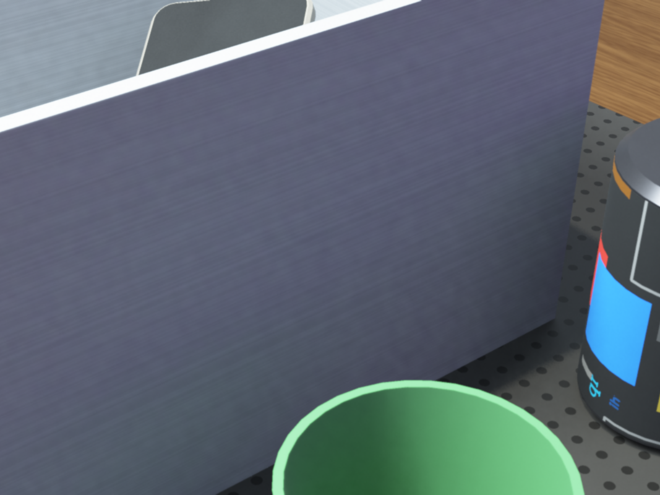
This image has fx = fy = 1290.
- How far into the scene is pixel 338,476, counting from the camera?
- 39.6 centimeters
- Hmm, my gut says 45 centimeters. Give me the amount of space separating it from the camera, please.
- 39.6 centimeters
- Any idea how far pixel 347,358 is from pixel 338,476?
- 8.4 centimeters
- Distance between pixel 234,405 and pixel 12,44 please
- 20.2 centimeters
